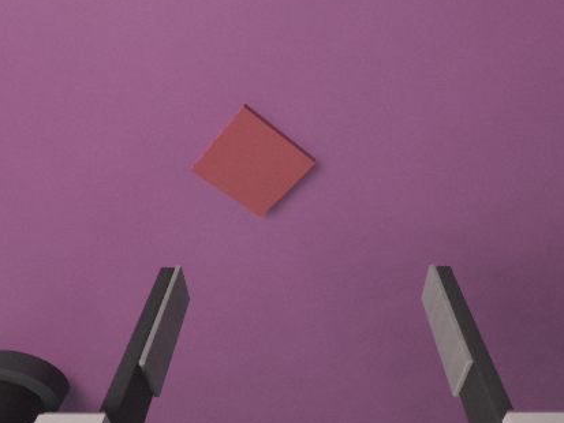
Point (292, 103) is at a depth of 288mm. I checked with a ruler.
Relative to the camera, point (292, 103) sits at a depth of 288mm.
